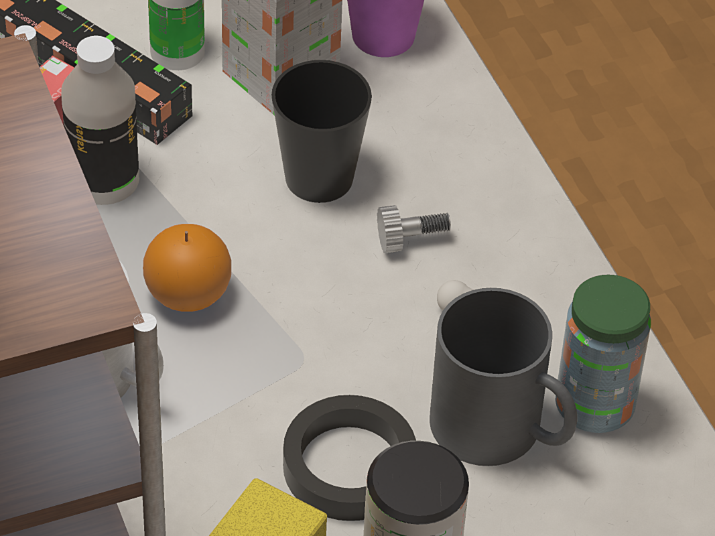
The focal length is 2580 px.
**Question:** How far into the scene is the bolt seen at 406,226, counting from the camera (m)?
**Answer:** roughly 2.13 m

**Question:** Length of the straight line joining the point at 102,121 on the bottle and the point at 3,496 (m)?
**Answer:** roughly 0.57 m

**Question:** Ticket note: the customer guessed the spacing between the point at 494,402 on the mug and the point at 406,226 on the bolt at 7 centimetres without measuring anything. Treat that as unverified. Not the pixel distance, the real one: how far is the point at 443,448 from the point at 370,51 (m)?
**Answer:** roughly 0.53 m

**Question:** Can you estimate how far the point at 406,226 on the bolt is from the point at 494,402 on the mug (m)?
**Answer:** roughly 0.24 m

